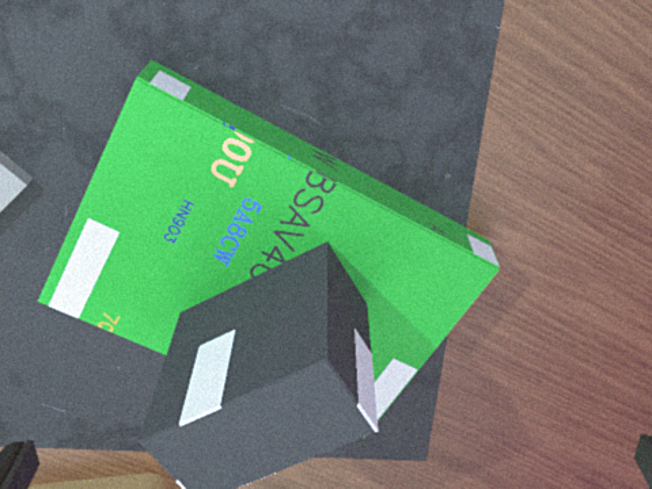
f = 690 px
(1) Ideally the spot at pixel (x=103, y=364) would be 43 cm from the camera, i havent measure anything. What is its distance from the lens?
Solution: 36.8 cm
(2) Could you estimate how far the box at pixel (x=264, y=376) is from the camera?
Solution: 24.1 cm
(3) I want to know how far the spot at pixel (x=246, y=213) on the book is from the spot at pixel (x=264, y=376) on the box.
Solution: 8.1 cm
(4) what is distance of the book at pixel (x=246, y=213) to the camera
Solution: 29.5 cm
